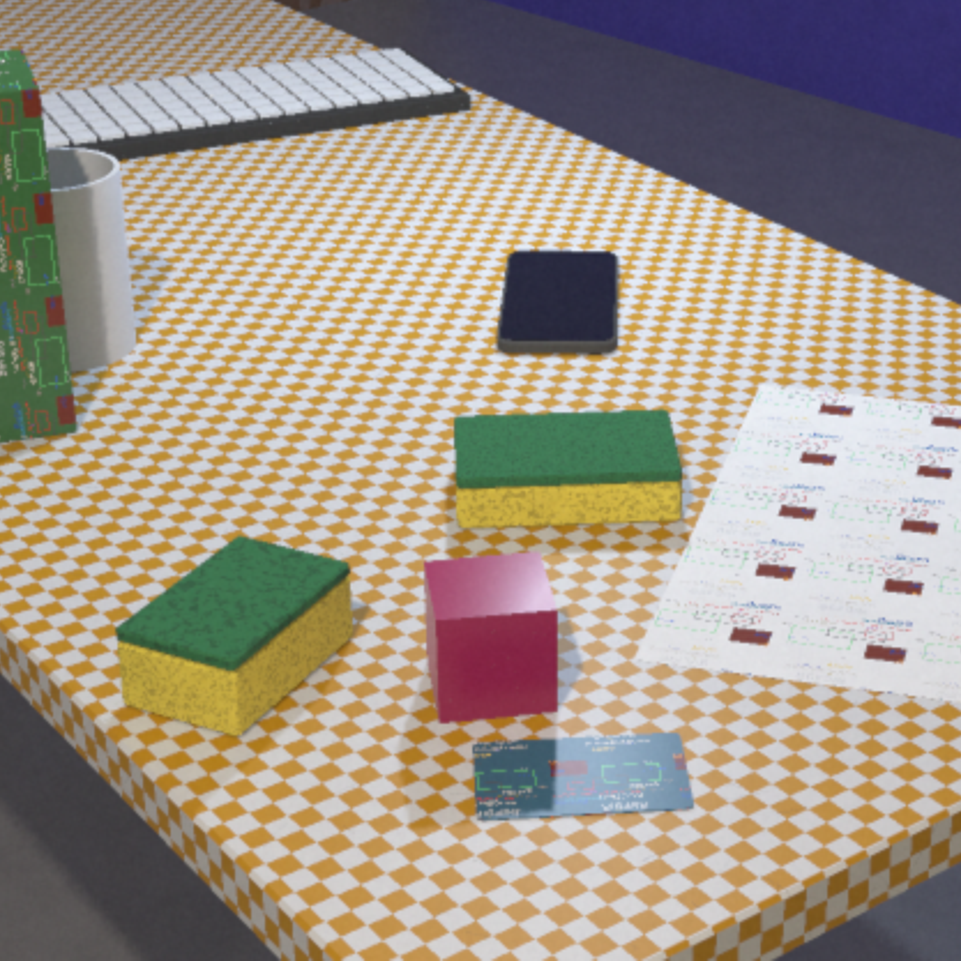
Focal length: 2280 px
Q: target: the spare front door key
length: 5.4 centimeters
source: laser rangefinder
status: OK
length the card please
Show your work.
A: Distance from the camera ≈ 91.9 cm
Edge pixels: (476, 781), (686, 770)
Apparent size = sqrt((686 - 476)^2 + (781 - 770)^2) = 210 px
Actual size = distance from the camera * apparent size / focal length = 91.9 * 210 / 2280 = 8.5 cm
